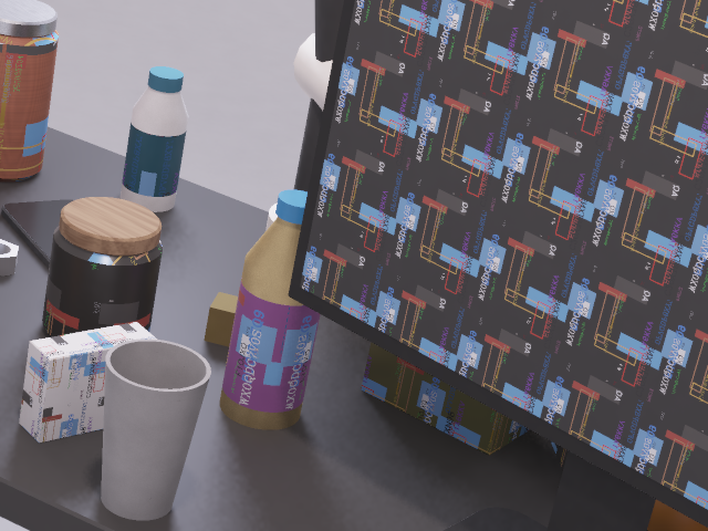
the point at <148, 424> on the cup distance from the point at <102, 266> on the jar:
22.3 centimetres
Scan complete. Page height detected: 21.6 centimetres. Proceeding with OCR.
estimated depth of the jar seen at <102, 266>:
140.2 centimetres
